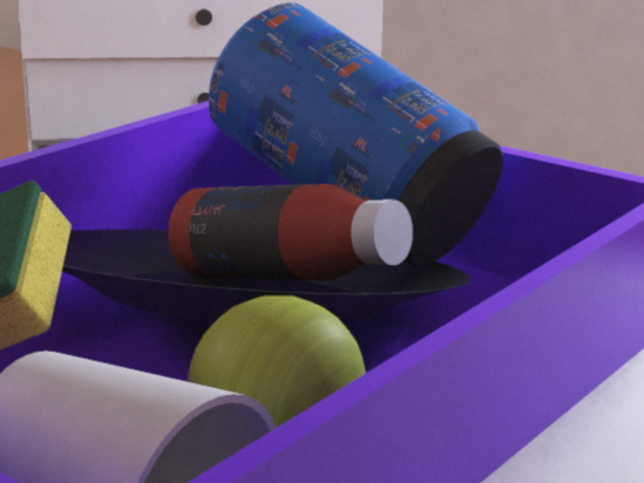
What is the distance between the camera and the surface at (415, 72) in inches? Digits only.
142

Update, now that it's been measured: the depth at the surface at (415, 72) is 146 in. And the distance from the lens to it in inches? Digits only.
146

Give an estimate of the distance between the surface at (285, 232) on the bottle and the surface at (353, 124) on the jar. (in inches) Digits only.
3

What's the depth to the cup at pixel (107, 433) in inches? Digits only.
16

